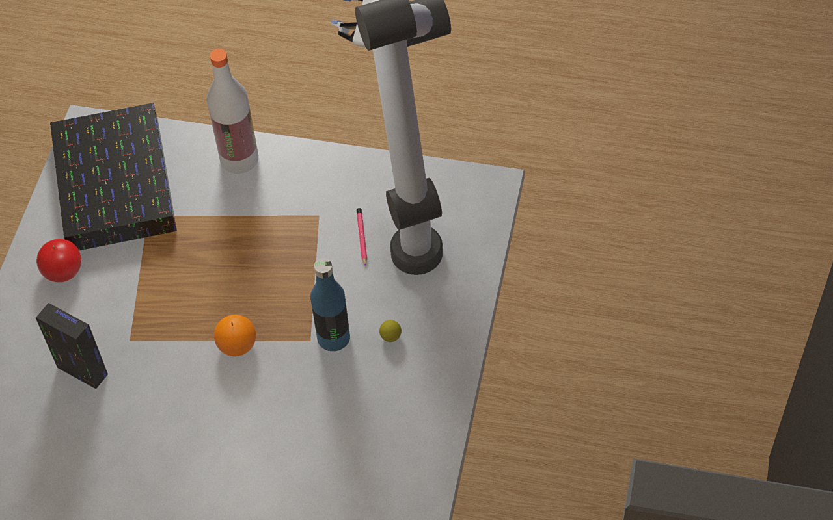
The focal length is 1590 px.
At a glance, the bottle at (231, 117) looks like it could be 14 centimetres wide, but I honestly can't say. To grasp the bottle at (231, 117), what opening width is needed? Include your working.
Depth: about 294.6 cm
Endpoints: (209, 115), (249, 107)
Size in pixels = sqrt((249 - 209)^2 + (115 - 107)^2) = 41 px
Real size = depth * size in pixels / focal length = 294.6 * 41 / 1590 = 7.6 cm
